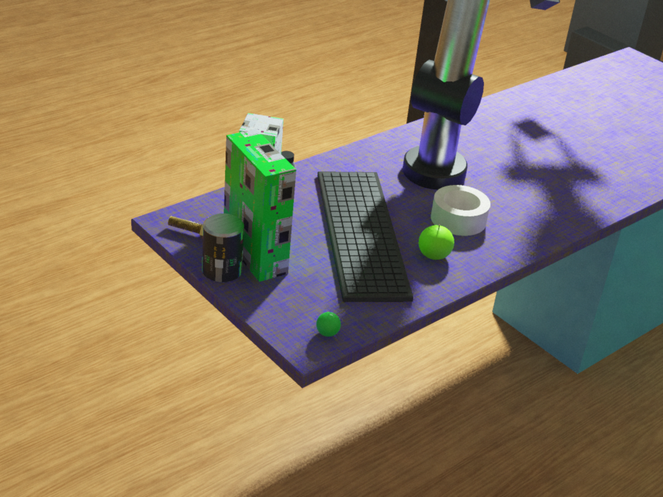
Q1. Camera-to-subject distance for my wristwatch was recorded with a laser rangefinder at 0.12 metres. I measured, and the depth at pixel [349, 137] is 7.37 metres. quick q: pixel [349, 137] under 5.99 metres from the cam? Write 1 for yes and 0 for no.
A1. 0

